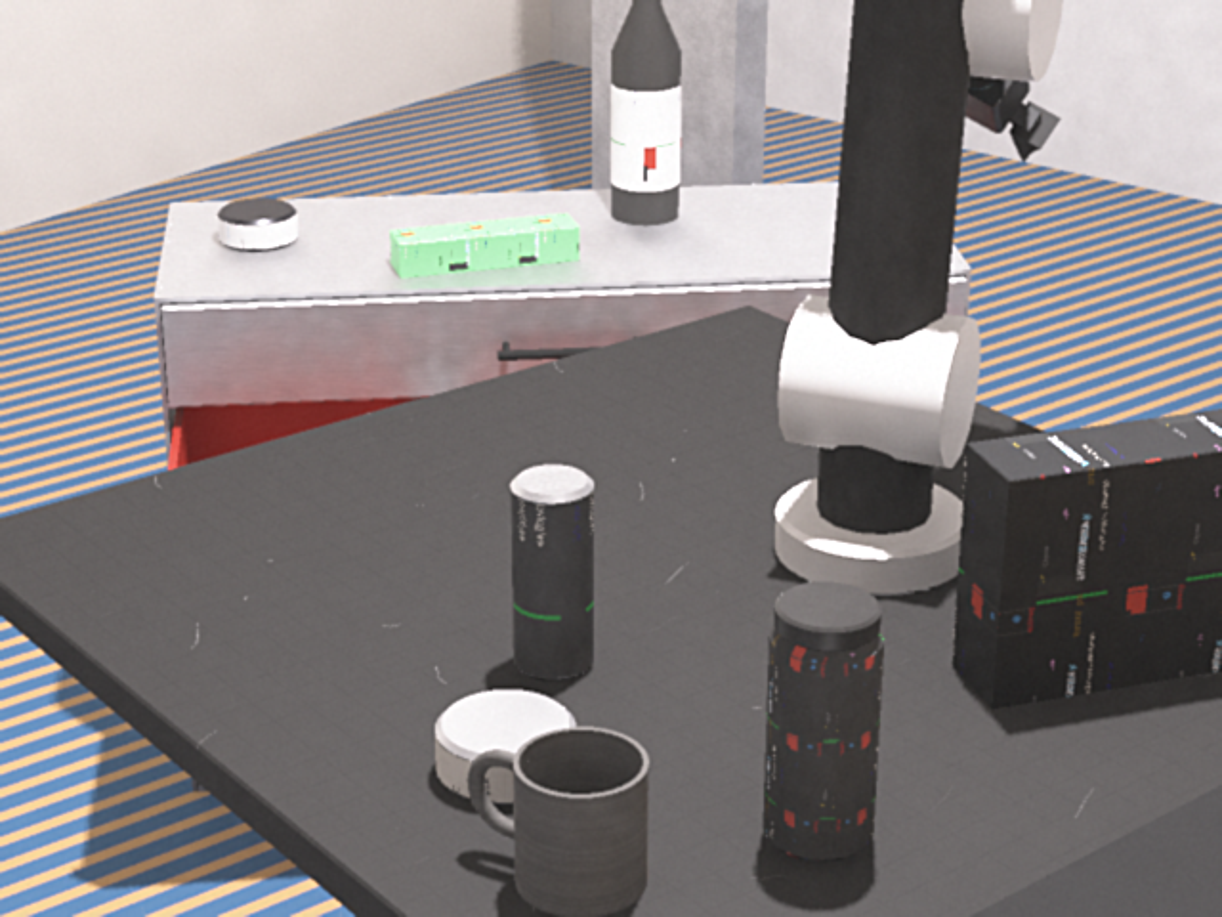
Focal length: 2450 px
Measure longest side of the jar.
0.16 m
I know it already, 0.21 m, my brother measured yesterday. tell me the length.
0.21 m
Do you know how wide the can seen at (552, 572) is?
0.07 m
